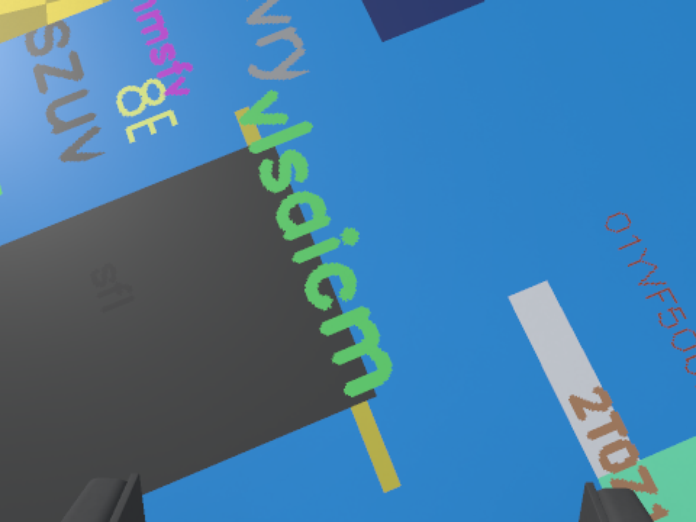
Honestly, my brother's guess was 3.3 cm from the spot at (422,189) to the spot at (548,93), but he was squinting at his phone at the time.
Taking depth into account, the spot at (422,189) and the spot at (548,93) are 3.2 cm apart.
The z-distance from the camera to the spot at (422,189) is 14.2 cm.
